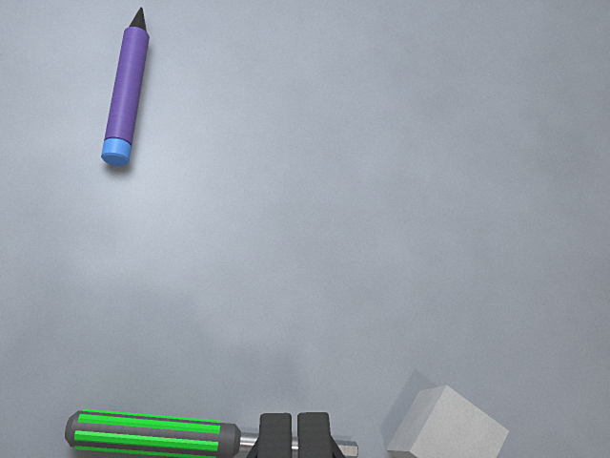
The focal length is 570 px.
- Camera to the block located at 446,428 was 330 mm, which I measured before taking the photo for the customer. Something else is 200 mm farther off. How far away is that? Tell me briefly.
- Going by the figure you gave, it's 530 mm.
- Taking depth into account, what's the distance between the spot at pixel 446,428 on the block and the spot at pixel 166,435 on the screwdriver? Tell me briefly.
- It comes to 162 mm.
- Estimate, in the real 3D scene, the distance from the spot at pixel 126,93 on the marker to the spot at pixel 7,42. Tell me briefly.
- Straight line: 104 mm.
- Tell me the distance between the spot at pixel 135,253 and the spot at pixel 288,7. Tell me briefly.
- 242 mm
